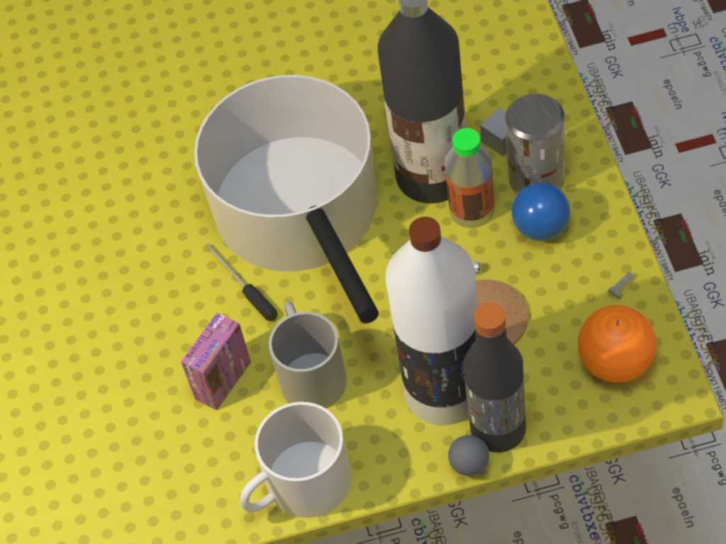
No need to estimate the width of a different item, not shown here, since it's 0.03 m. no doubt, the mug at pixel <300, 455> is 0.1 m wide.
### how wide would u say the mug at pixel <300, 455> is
0.1 m

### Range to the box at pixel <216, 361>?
approx. 1.95 m

